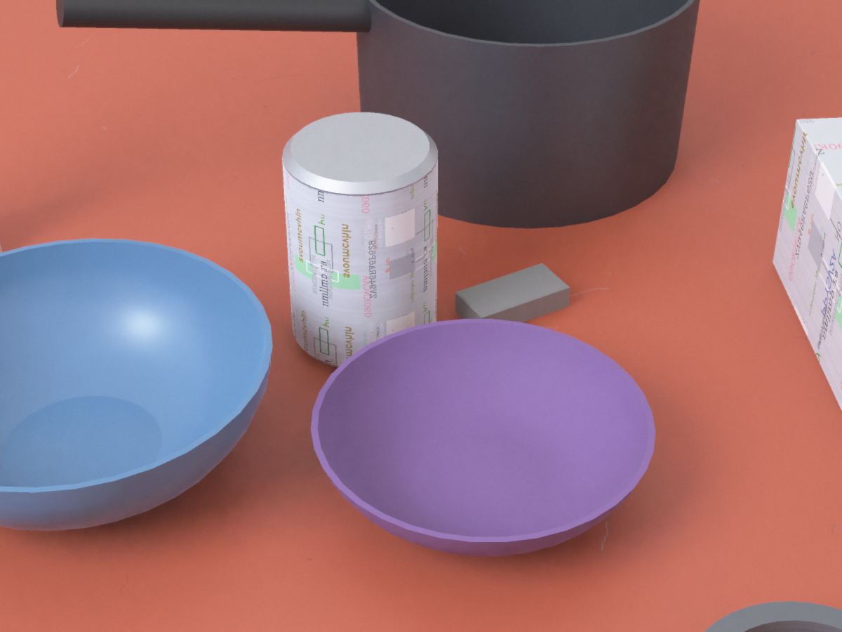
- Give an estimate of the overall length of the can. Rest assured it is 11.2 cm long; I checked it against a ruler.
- 11.2 cm.
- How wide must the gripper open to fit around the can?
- 7.2 cm.
